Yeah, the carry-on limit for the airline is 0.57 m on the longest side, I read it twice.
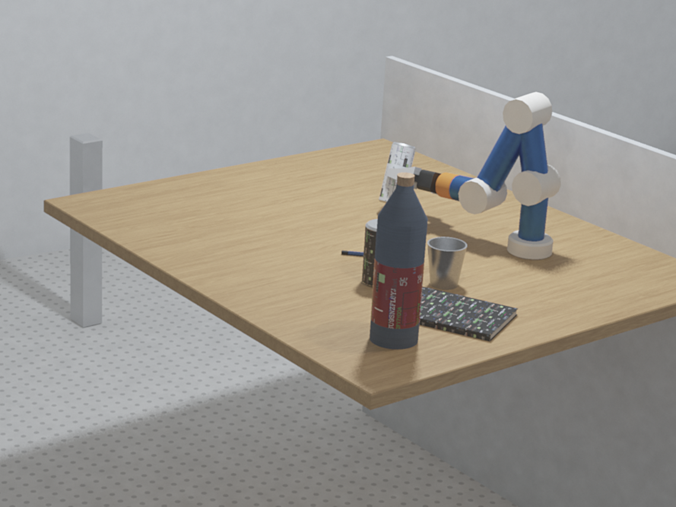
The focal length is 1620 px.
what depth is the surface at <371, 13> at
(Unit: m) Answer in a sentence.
It's 5.69 m away.
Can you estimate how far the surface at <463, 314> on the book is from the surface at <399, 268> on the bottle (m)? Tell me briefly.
0.24 m or so.
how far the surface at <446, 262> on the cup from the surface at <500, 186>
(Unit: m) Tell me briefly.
About 0.29 m, straight-line.
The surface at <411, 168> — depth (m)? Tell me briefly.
3.44 m from the camera.
